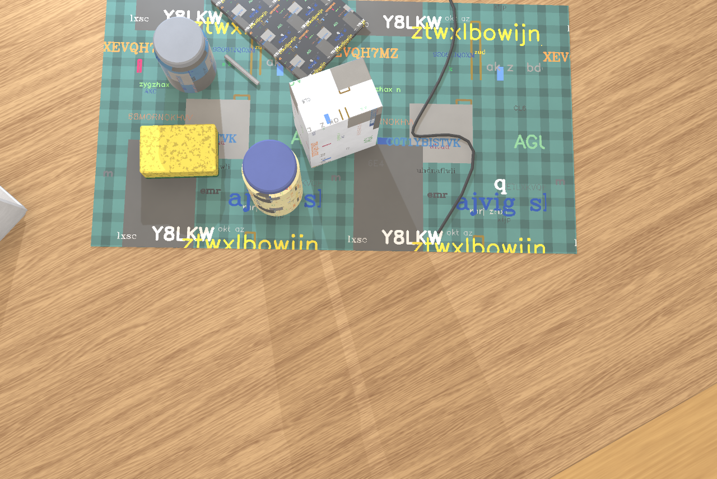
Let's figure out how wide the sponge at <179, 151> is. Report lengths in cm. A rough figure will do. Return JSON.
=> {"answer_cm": 7}
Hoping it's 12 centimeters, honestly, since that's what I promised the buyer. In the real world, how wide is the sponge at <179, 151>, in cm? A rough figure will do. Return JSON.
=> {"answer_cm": 7}
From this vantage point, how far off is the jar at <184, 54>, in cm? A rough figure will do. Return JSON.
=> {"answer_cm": 103}
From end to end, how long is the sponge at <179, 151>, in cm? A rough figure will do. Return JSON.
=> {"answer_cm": 10}
